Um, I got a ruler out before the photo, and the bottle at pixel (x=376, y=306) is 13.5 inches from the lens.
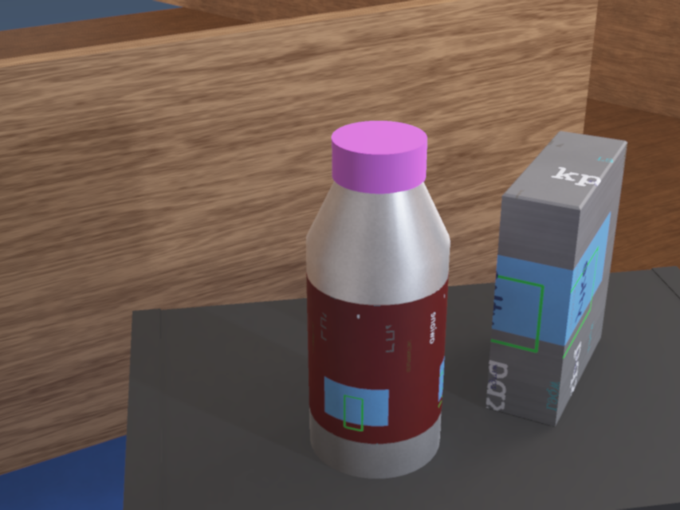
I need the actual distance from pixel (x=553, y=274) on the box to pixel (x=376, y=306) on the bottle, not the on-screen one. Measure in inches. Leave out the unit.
3
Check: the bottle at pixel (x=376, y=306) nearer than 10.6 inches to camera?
No.
